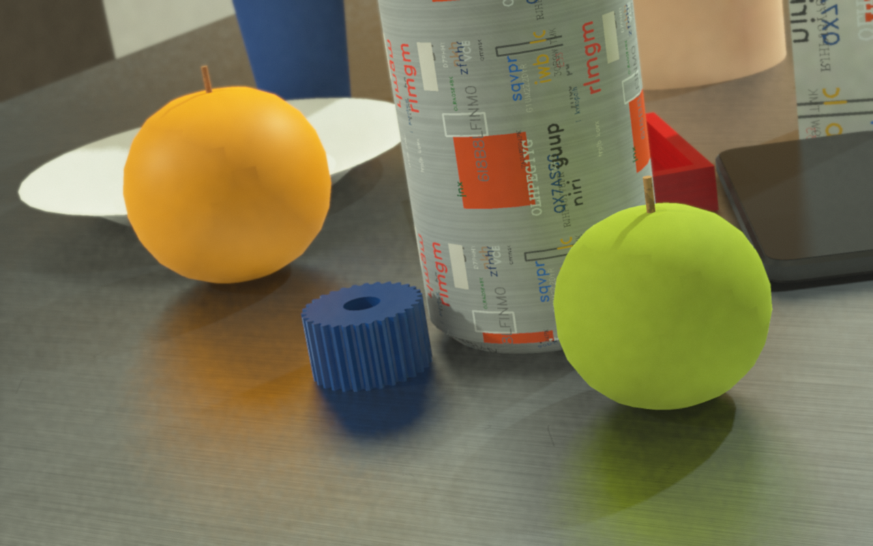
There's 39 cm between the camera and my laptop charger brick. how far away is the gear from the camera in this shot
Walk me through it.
Actual span ≈ 3.8 cm
Edges: (308, 346), (427, 326)
Span in pixels = √((427 − 308)² + (346 − 326)²) = 121 px
Focal length ≈ 1580 px
Distance from the camera = focal length × actual span / span in pixels = 1580 × 3.8 / 121 = 49.6 cm
